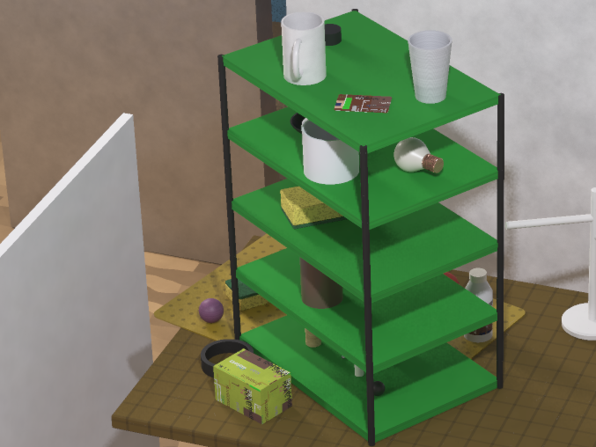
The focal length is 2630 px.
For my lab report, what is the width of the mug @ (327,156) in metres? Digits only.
0.1
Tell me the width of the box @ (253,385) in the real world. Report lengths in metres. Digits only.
0.1
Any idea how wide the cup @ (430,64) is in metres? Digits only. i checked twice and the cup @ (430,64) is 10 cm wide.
0.1
